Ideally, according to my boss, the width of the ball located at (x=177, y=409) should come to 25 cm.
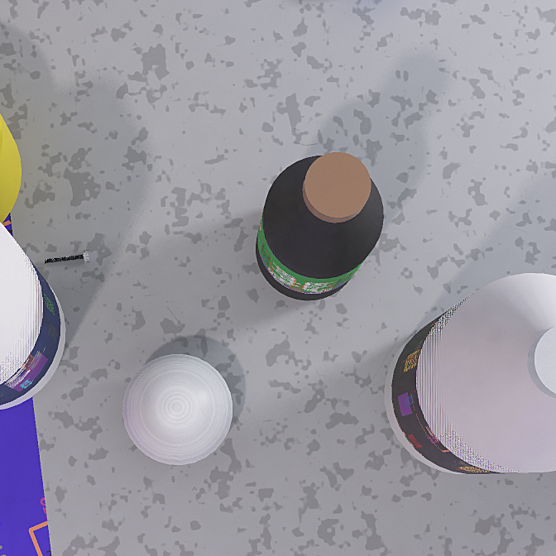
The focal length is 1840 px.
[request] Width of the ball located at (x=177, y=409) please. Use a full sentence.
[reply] The ball located at (x=177, y=409) has a width of 5.9 cm.
